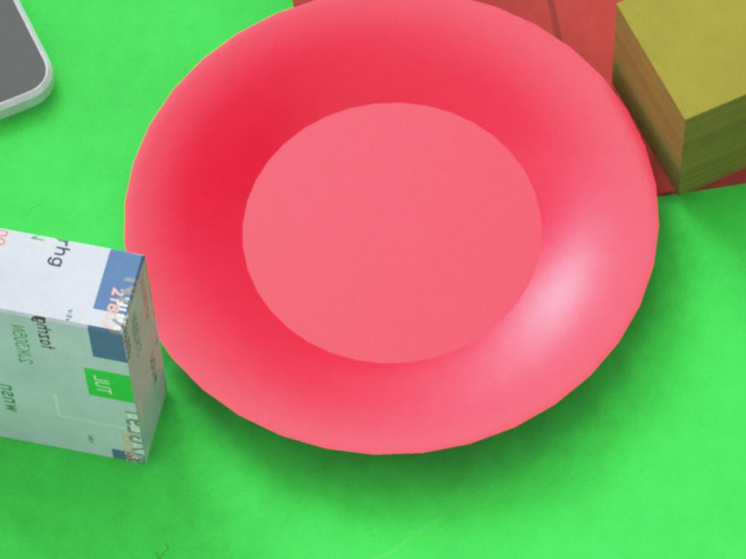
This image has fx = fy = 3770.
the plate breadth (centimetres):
16
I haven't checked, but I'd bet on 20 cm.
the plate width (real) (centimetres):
16
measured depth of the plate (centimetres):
120
